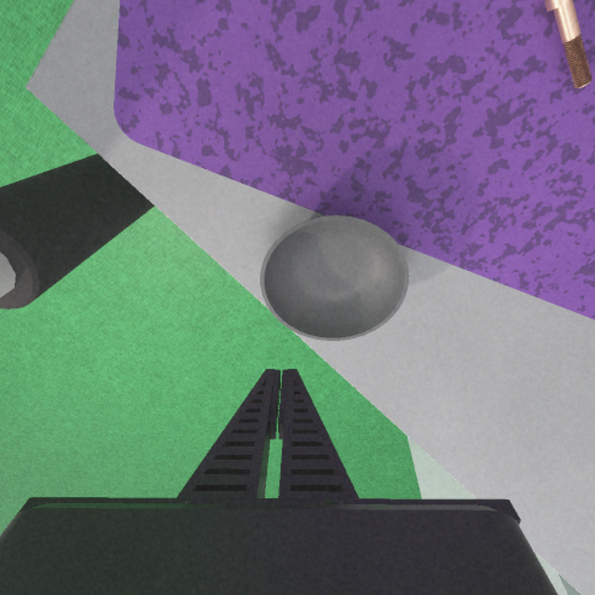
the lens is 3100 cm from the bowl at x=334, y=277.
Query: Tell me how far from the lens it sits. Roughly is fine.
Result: I think there's been a mix-up: it looks like 26 cm, not 3100 cm.
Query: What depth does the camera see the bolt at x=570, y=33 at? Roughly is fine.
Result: 16 cm
